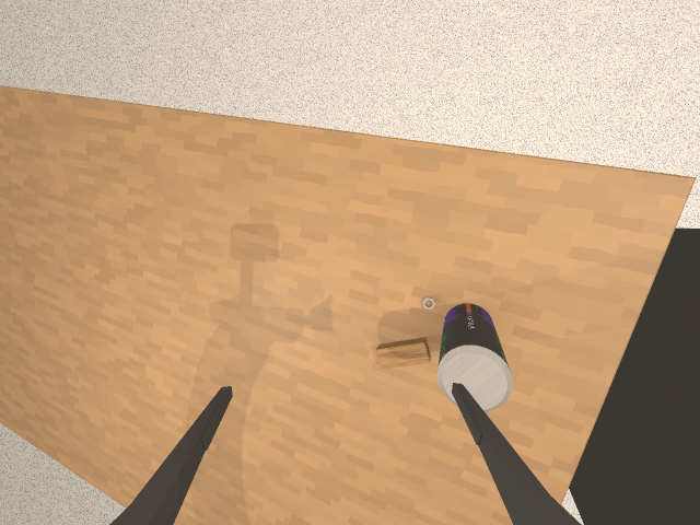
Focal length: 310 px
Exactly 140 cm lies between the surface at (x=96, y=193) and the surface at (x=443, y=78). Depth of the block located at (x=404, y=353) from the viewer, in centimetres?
about 49.2 cm

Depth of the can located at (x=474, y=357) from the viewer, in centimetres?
about 30.4 cm

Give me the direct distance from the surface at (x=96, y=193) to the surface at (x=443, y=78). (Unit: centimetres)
140 cm

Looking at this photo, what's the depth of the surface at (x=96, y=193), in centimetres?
about 71.5 cm

